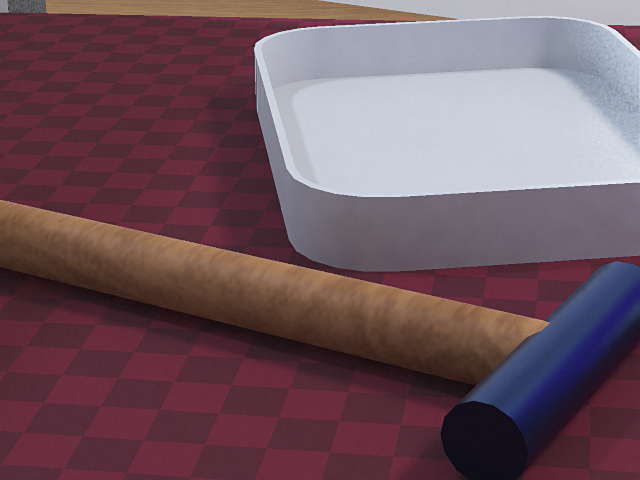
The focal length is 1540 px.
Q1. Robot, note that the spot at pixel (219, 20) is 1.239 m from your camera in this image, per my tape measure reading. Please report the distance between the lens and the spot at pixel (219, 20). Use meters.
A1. 1.239

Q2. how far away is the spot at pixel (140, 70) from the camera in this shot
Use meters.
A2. 1.112

